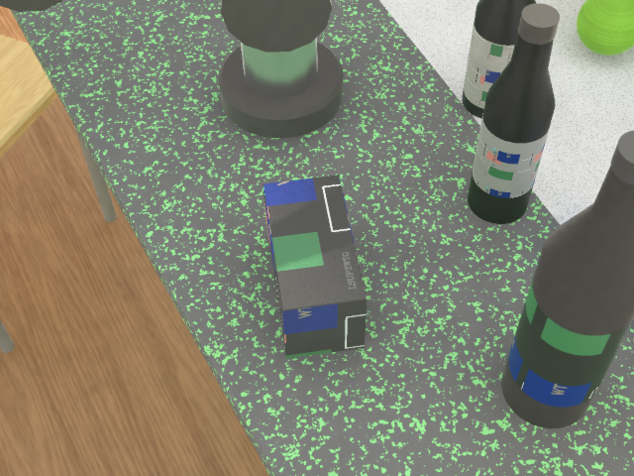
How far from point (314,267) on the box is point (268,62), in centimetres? approximately 25.4 centimeters
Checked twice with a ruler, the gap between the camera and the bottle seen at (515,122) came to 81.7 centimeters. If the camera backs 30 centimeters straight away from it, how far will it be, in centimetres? 111.7 centimeters
